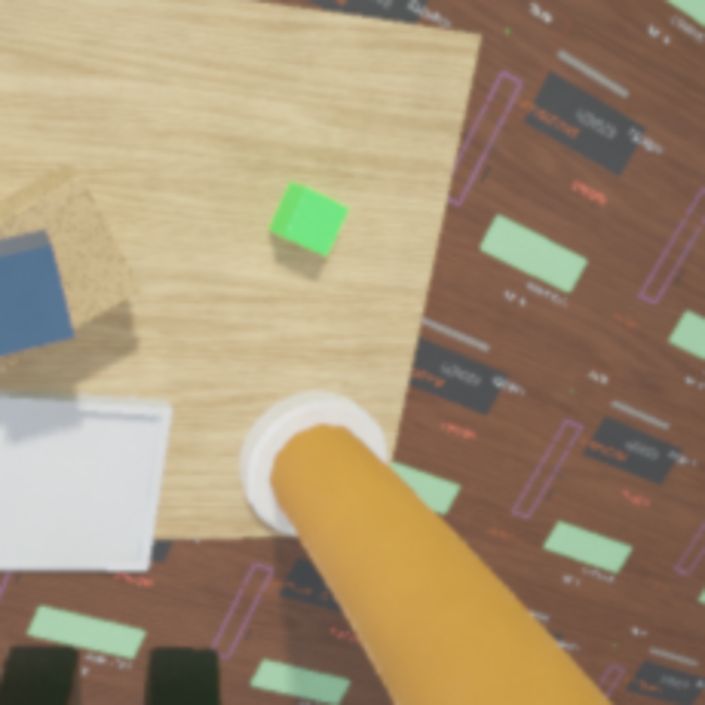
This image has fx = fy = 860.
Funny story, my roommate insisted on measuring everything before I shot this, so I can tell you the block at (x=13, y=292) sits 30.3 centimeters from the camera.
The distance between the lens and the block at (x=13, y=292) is 30.3 centimeters.
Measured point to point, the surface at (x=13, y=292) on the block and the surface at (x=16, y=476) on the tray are 14.9 centimeters apart.
